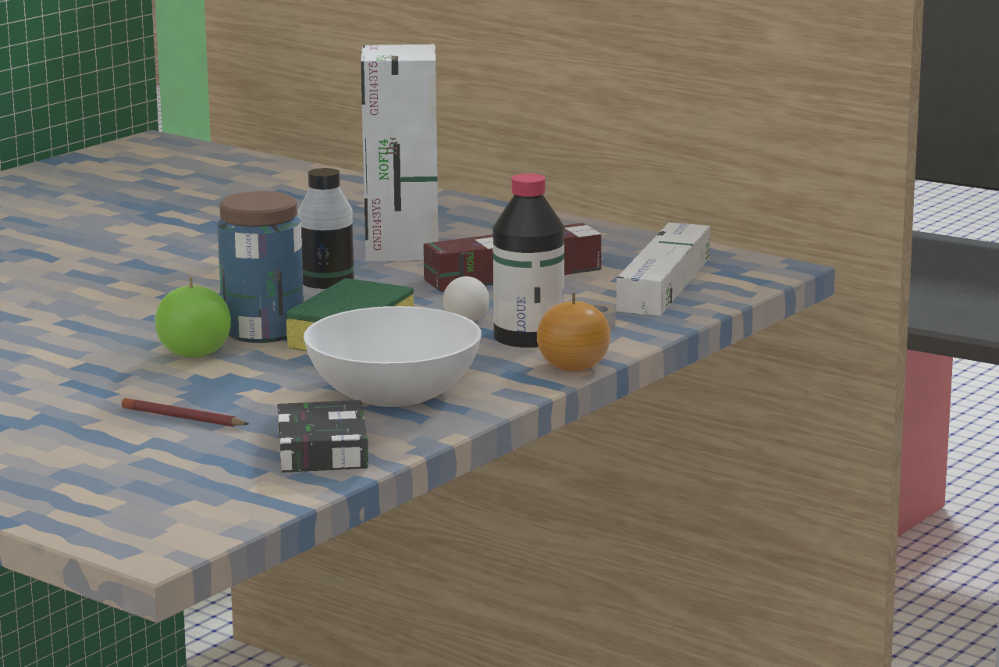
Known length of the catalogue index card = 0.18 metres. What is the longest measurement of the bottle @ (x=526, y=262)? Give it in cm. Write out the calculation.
Distance from the camera ≈ 221.1 cm
Endpoints: (528, 173), (528, 347)
Span in pixels = 347 - 173 = 174 px
Focal length ≈ 2470 px
Actual span = distance from the camera × span in pixels / focal length = 221.1 × 174 / 2470 = 15.6 cm
